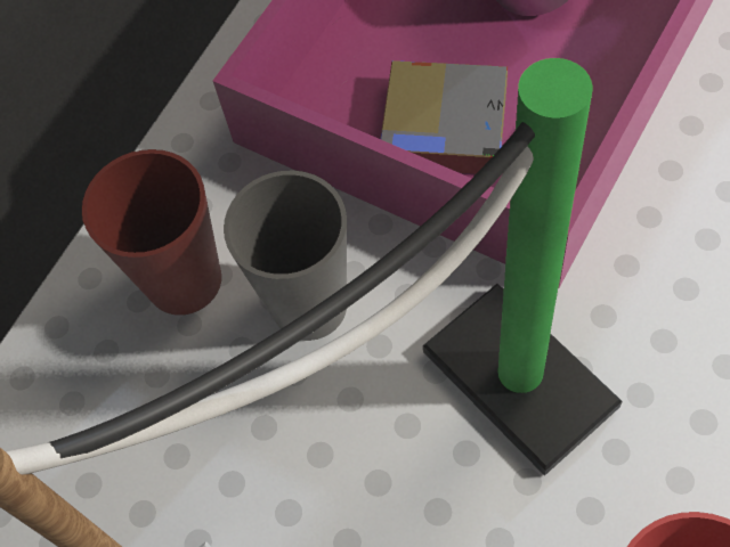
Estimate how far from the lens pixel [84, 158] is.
0.993 metres

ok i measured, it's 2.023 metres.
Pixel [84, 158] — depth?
2.023 metres

